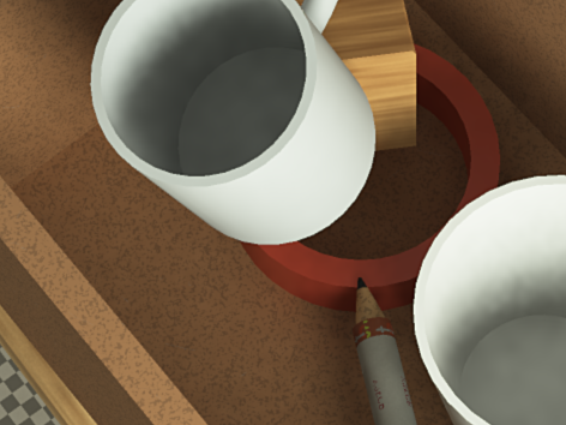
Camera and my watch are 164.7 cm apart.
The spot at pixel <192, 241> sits 81.2 cm from the camera.
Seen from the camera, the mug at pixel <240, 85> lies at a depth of 74.2 cm.
